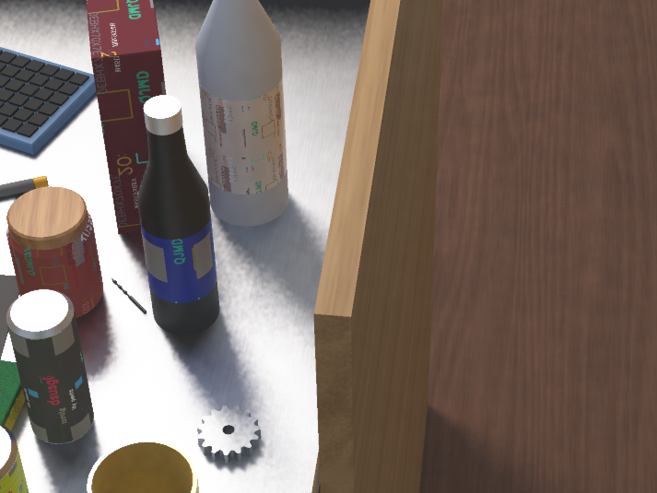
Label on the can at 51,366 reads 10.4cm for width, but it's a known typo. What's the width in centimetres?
5.1cm.
